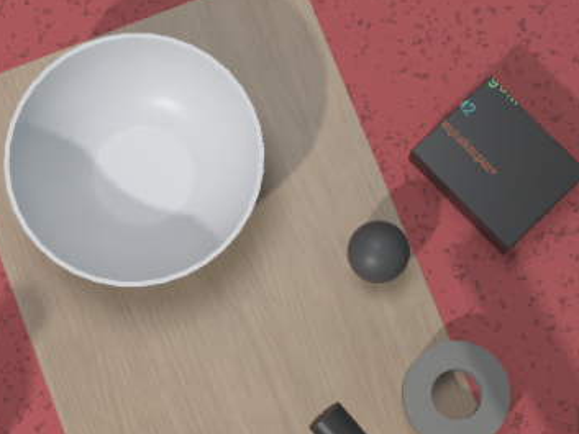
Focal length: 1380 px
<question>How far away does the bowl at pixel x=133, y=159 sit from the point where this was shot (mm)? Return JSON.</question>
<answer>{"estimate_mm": 899}</answer>
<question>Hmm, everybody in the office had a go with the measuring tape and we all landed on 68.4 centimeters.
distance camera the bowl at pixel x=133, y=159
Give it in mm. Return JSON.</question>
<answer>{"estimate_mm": 684}</answer>
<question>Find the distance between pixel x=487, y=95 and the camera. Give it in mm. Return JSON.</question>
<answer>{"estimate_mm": 668}</answer>
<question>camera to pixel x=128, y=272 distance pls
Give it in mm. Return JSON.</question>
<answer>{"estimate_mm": 652}</answer>
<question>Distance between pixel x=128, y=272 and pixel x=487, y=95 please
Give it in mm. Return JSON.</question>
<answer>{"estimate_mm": 193}</answer>
